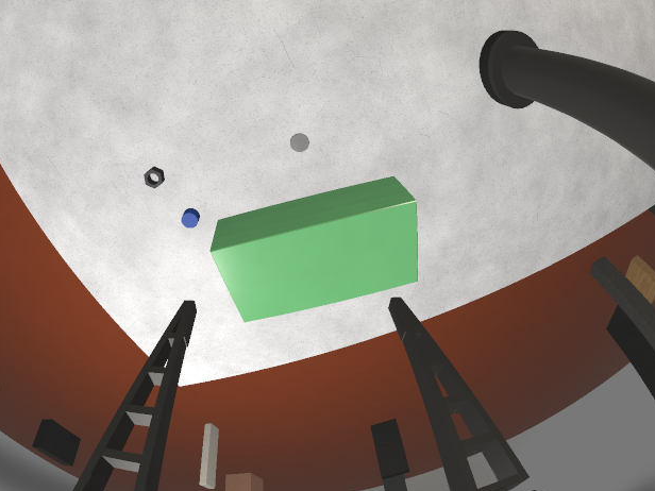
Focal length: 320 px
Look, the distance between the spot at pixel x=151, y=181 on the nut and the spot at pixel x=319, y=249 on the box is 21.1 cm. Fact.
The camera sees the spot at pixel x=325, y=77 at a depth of 31.1 cm.
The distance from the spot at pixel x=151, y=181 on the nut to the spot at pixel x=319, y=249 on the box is 21.1 cm.
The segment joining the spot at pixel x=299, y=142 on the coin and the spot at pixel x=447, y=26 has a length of 22.5 cm.
